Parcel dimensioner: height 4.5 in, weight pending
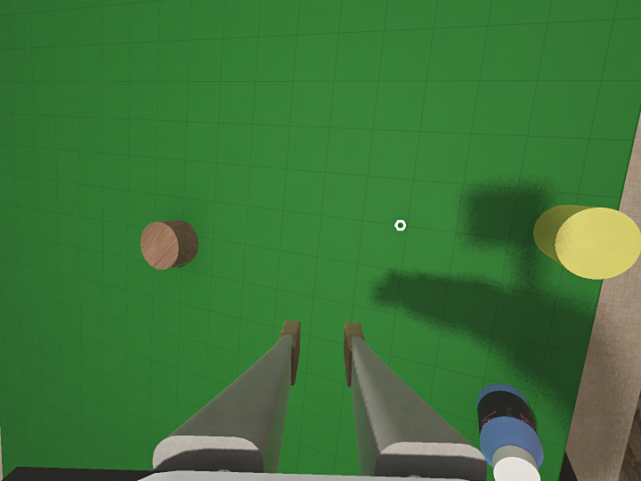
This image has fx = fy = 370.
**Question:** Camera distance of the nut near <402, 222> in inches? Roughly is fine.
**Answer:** 14

